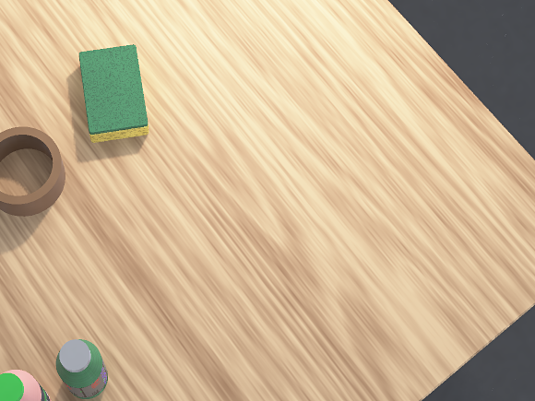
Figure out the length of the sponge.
12 cm
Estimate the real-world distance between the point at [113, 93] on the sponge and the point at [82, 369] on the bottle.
36 cm
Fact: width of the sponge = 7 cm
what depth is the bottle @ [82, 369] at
101 cm
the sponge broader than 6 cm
Yep
